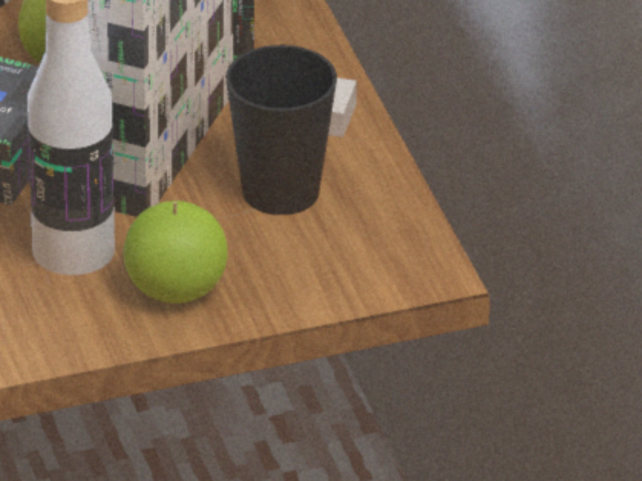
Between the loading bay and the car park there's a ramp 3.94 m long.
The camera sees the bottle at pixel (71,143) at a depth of 3.63 m.
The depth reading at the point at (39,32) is 3.86 m.
